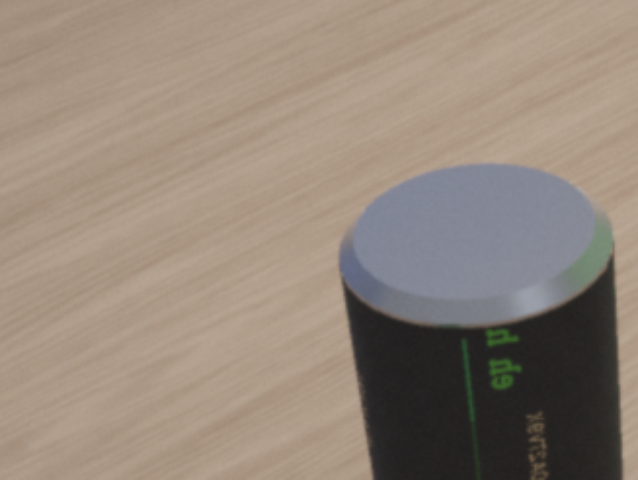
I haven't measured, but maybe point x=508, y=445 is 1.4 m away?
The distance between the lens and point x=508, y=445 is 0.39 m.
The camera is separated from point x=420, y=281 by 0.38 m.
